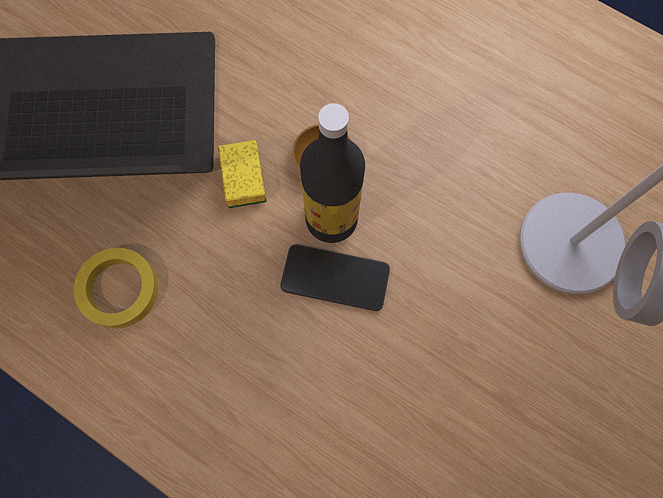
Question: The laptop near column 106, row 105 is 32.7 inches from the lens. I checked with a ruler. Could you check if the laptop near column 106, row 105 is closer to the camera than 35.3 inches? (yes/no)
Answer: yes

